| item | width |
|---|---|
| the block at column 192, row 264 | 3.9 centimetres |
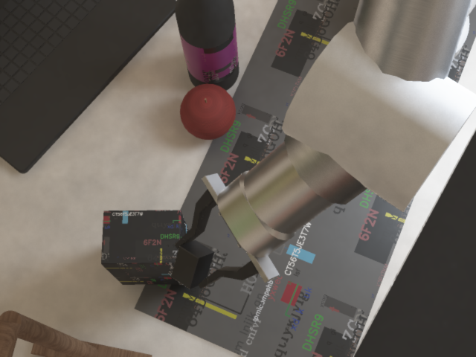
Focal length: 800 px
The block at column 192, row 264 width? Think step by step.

True span ≈ 3.9 cm, as given
So the width is 3.9 cm.
